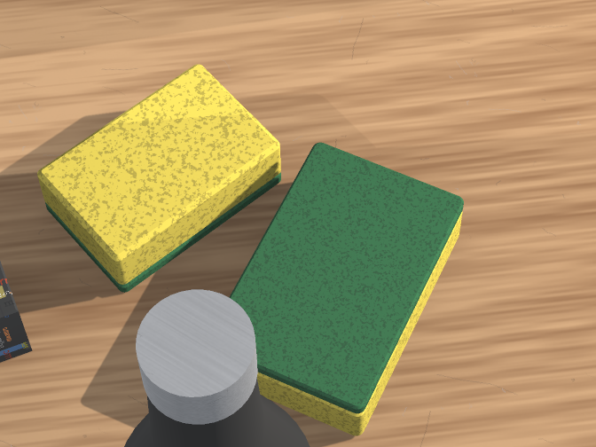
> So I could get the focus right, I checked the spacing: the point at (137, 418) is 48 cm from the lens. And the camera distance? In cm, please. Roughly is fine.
48 cm
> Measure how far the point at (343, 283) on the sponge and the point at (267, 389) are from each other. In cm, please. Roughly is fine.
Approximately 4 cm
